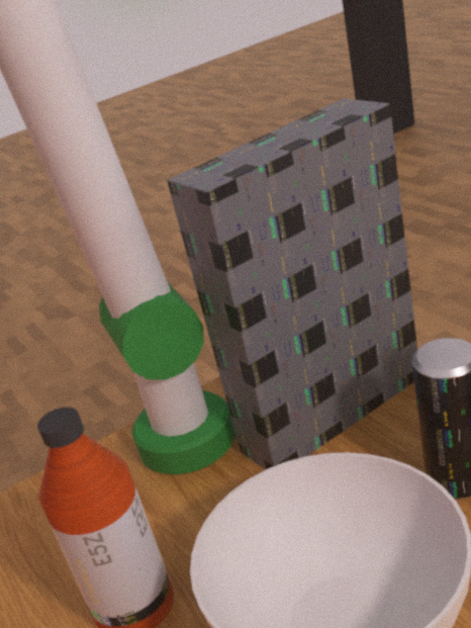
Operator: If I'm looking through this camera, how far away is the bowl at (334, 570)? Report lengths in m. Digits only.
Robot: 0.628
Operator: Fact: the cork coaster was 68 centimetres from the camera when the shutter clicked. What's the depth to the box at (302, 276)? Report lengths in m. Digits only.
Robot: 0.692
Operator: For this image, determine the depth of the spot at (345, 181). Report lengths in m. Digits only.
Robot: 0.689
